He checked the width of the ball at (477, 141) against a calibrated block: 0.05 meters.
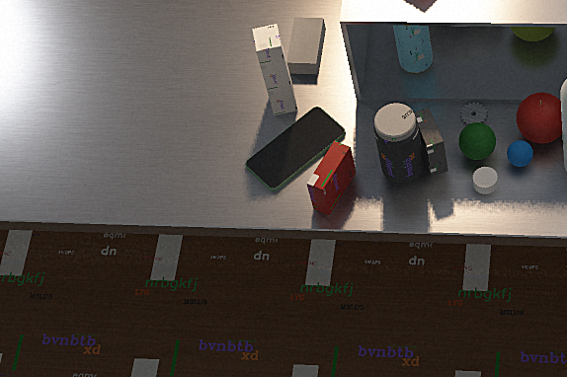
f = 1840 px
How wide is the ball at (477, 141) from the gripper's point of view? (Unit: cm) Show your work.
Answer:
True size = 5.0 cm (given)
So the width is 5.0 cm.
